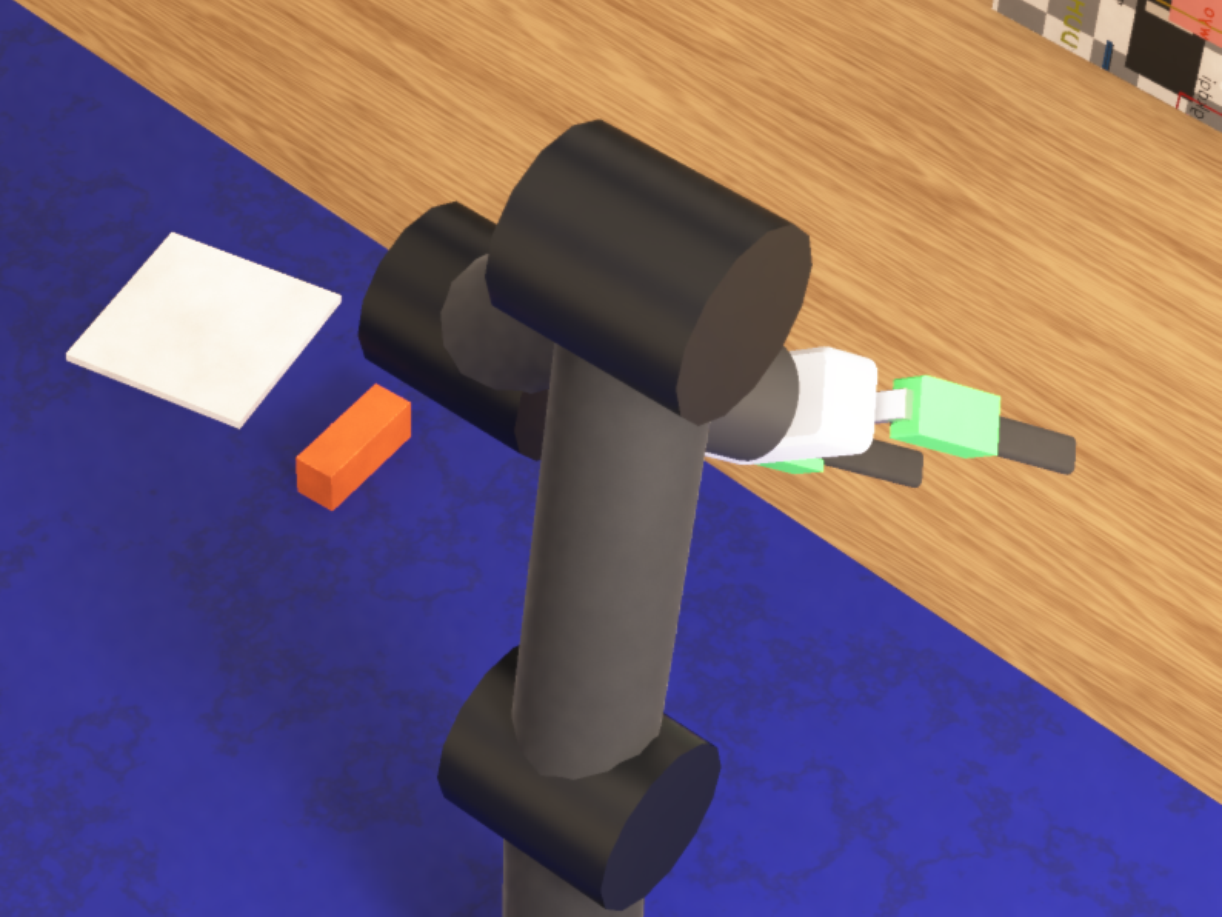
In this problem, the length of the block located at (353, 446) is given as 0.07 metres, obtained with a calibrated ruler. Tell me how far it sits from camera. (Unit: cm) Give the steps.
Real size = 7.0 cm (given)
Opposite edges: (303, 494), (403, 400)
Size in the image = √((403 − 303)² + (494 − 400)²) = 137 px
Focal length ≈ 3120 px
Distance = focal length × real size / size in the image = 3120 × 7.0 / 137 = 159.4 cm
